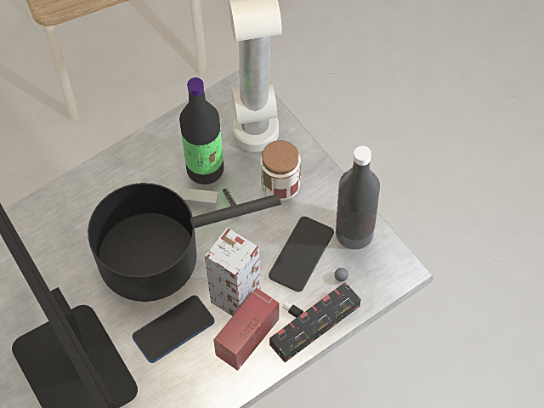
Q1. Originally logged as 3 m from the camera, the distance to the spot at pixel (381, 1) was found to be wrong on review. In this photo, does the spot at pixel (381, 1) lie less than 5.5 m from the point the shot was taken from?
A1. yes

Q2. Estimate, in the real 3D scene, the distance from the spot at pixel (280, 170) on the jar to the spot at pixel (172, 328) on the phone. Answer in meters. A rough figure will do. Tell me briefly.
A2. 0.4 m

